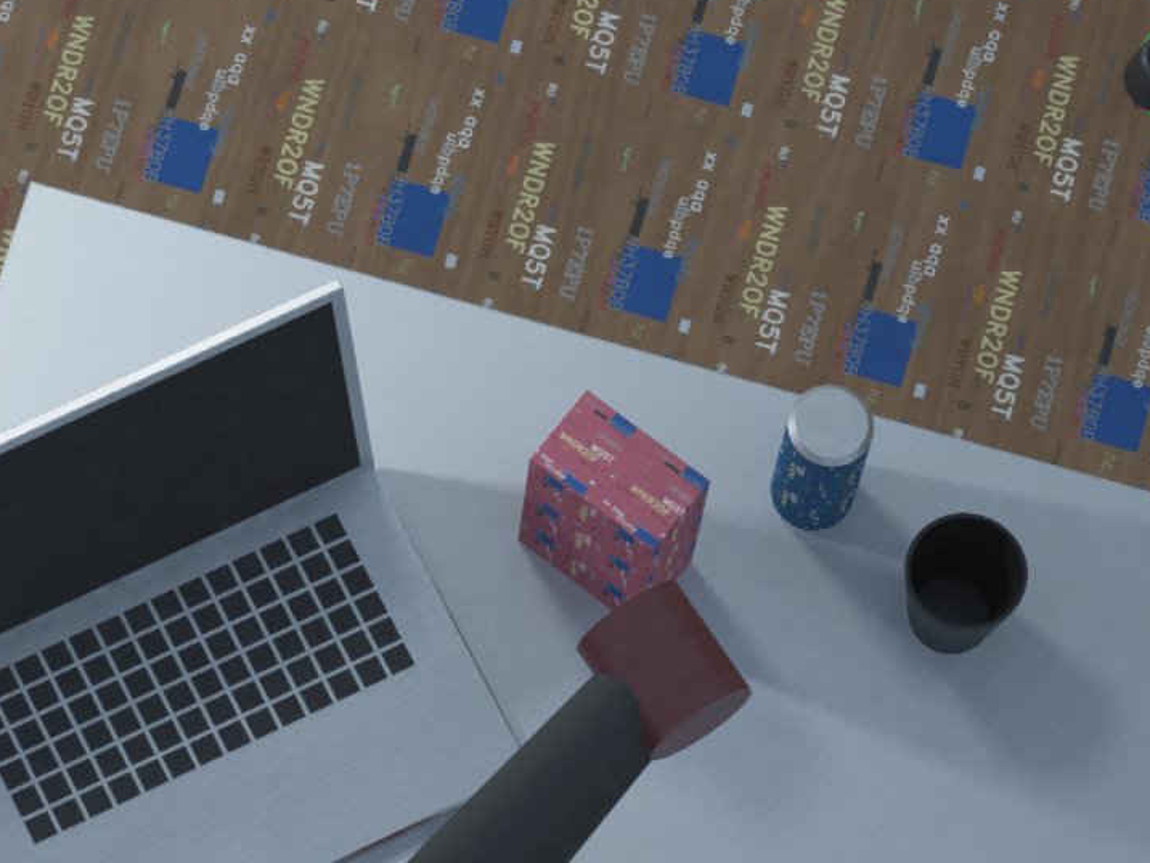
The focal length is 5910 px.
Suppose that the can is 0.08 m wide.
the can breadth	0.08 m
